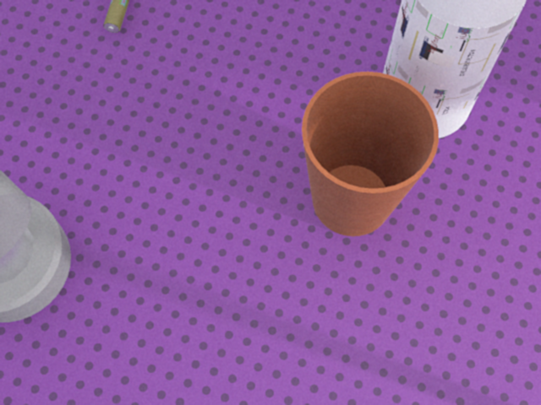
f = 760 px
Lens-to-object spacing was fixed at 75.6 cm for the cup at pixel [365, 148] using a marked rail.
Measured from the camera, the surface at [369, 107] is 69.7 cm away.
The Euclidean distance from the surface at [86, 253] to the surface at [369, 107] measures 31.2 cm.
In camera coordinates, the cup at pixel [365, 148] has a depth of 75.6 cm.
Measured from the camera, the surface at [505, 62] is 84.1 cm away.
